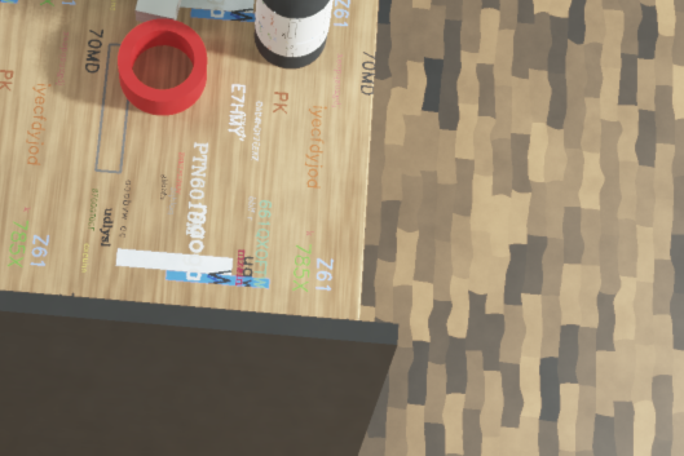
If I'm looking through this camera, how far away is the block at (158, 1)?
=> 2.54 m
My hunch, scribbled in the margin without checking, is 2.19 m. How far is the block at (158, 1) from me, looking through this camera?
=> 2.54 m
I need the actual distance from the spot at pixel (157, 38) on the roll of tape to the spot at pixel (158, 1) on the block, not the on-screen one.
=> 0.04 m
